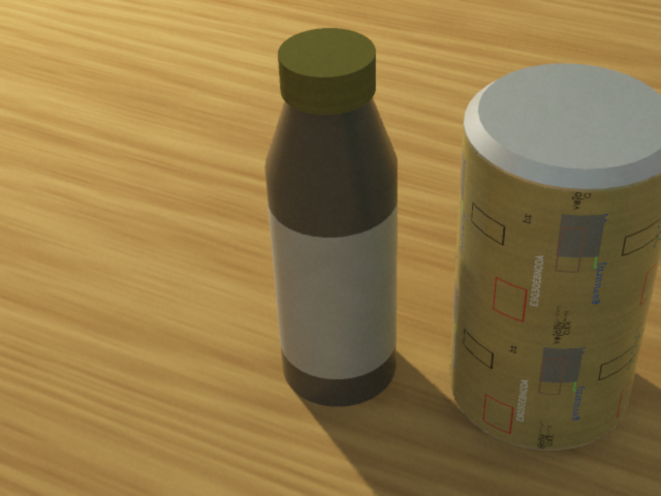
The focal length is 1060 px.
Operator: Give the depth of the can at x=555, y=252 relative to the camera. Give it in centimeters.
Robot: Looks like 31.5 cm.
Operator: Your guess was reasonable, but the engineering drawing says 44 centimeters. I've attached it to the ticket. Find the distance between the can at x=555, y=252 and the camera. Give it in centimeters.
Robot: From what you told me, 44 cm.
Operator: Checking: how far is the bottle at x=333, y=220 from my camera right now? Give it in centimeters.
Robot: 47.4 cm from the camera.
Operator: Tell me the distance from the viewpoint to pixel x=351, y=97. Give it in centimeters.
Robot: 44.7 cm.
